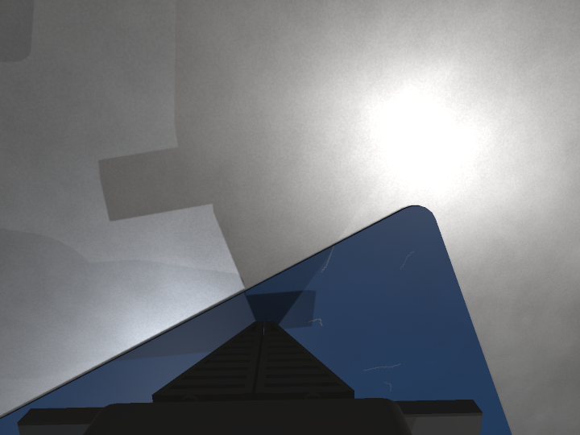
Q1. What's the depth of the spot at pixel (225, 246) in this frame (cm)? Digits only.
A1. 13.7

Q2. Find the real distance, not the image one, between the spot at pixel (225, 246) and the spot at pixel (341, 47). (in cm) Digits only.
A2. 8.8

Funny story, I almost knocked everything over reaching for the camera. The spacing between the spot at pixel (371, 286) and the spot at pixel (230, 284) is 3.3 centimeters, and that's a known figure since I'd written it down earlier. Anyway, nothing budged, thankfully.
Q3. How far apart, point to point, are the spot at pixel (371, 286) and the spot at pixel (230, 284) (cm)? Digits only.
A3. 3.3

